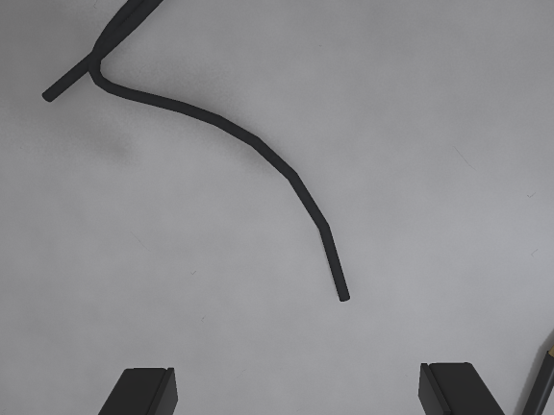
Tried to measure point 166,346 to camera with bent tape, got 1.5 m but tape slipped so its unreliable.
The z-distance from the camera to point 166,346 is 0.259 m.
